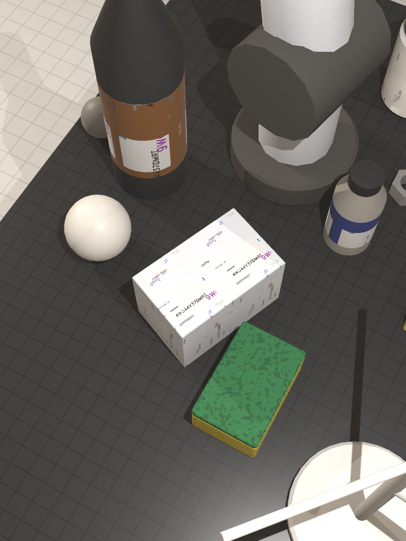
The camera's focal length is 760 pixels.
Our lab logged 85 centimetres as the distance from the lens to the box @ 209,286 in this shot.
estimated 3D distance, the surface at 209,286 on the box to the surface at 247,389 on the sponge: 12 centimetres
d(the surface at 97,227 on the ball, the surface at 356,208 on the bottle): 31 centimetres
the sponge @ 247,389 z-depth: 84 centimetres
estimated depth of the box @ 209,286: 85 centimetres
